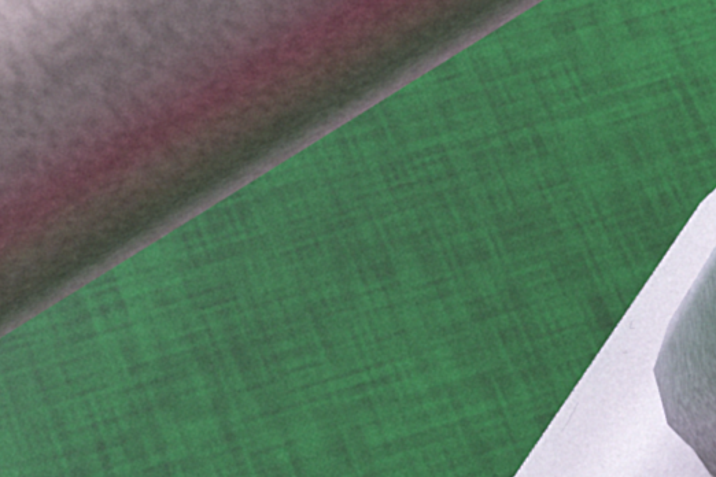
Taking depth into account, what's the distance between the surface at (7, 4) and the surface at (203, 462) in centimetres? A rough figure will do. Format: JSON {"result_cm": 44}
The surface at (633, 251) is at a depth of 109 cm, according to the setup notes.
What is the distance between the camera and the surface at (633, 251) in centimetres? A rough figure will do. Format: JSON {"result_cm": 109}
